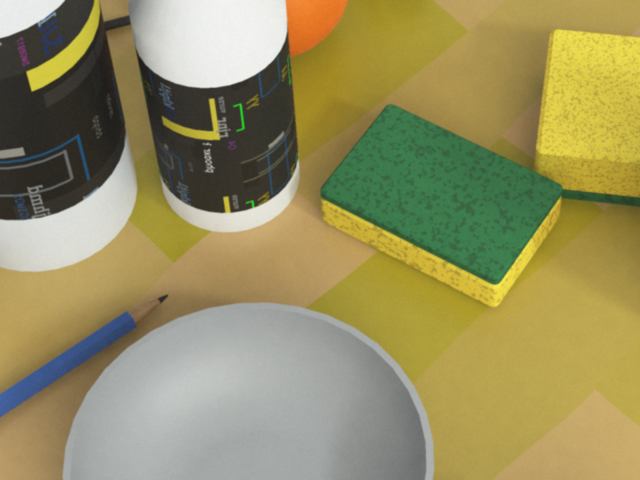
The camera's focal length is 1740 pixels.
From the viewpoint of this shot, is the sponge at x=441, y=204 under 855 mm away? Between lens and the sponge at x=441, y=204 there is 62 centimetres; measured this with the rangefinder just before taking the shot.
yes
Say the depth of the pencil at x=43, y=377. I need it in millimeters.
~601 mm
